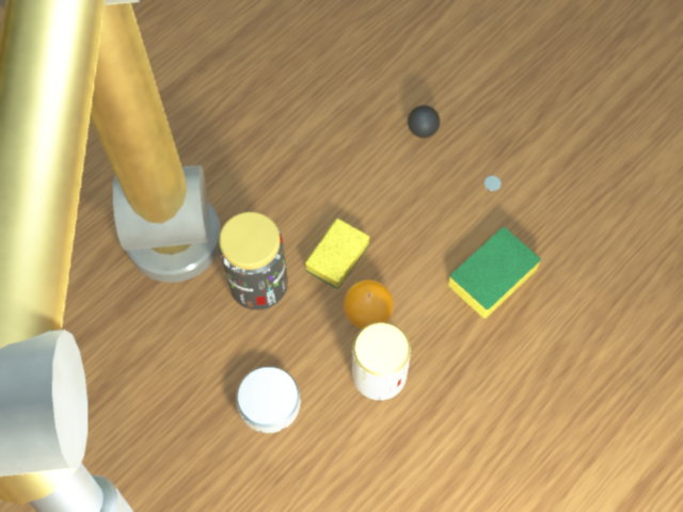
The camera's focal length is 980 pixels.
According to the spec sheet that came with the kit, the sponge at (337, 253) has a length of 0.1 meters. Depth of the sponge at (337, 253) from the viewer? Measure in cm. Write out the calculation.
Actual size = 10.0 cm (from the question)
Opposite edges: (319, 279), (354, 229)
Size in pixels = √((354 − 319)² + (279 − 229)²) = 61 px
Depth = focal length × actual size ÷ size in pixels = 980 × 10.0 ÷ 61 = 160.7 cm
